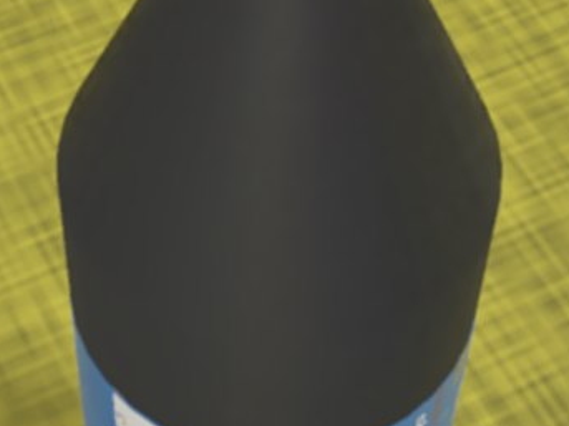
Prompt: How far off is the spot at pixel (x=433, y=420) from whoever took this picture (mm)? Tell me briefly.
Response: 335 mm, roughly.

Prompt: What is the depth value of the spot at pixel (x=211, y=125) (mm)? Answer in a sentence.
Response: The depth is 270 mm.

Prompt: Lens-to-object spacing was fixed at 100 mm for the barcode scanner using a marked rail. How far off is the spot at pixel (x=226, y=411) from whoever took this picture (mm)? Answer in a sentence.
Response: Its depth is about 306 mm.

